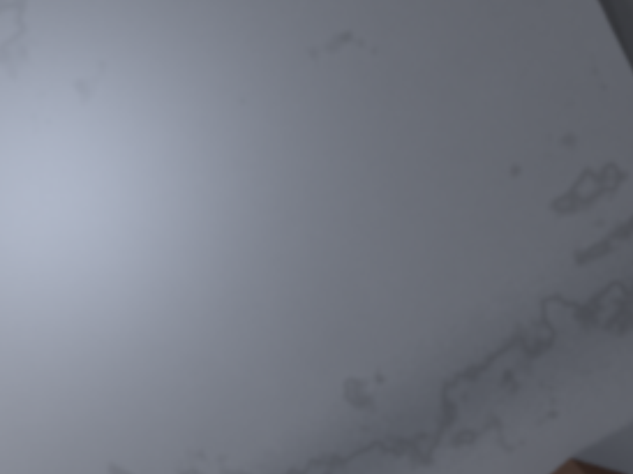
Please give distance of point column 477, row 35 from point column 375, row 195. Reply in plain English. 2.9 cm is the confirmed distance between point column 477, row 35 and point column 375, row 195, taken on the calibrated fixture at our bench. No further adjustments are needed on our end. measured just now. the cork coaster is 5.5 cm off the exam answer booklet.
It's 2.9 cm, as stated.
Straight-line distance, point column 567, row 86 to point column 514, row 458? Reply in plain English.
6.2 cm
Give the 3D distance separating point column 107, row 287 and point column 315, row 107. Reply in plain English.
Straight line: 4.4 cm.
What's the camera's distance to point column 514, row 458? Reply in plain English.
17.8 cm from the camera.
